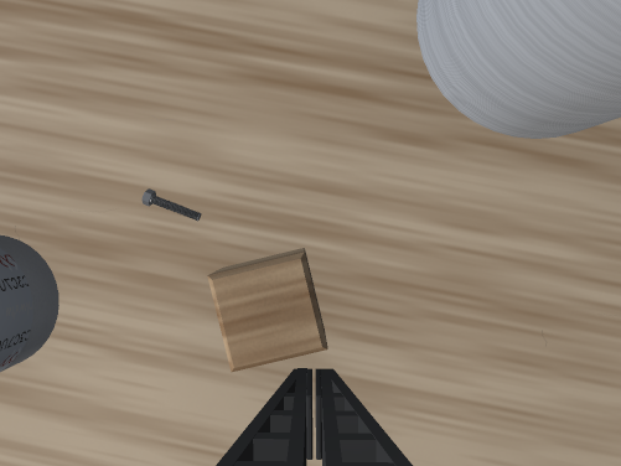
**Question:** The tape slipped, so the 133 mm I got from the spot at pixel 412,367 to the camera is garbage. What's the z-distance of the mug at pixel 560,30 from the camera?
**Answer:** ~91 mm

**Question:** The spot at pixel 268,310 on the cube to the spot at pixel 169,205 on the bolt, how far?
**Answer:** ~51 mm

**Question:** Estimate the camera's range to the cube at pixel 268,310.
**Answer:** ~126 mm

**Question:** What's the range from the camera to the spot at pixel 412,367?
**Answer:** ~154 mm

